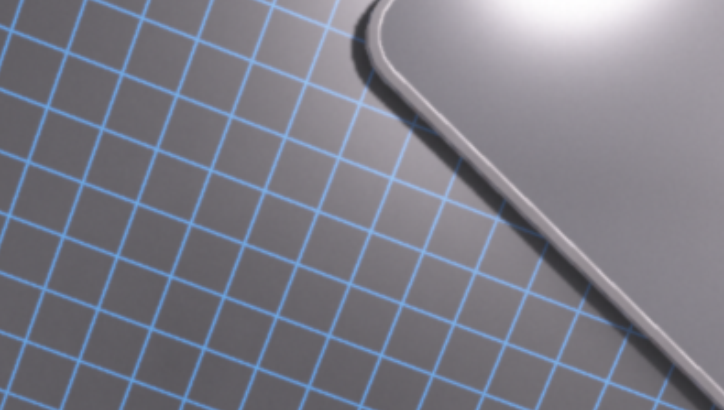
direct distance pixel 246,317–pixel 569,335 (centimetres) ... 6.5
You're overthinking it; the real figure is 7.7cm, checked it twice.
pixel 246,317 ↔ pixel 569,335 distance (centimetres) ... 7.7
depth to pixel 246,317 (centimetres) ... 21.6
